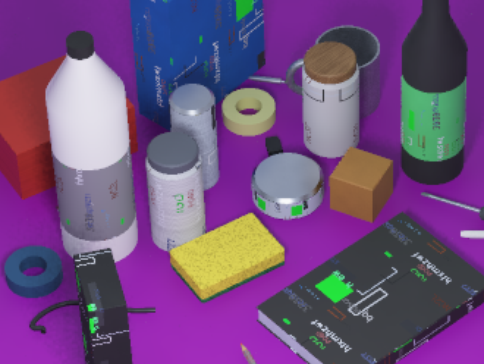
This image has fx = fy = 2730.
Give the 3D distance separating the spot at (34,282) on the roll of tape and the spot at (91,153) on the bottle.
Approx. 0.6 feet
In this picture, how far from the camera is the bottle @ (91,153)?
Approx. 10 feet
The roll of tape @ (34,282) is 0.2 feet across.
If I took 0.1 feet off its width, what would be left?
0.1 feet
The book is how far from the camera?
Approx. 9.5 feet
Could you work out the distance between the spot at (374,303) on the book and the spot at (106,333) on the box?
Approx. 1 foot
